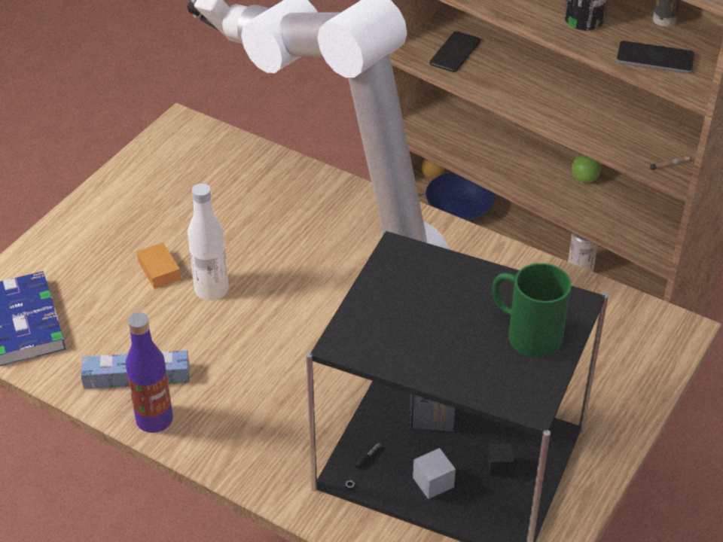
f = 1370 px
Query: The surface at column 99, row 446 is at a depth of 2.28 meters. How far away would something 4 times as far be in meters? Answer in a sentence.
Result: That would be 9.12 meters.
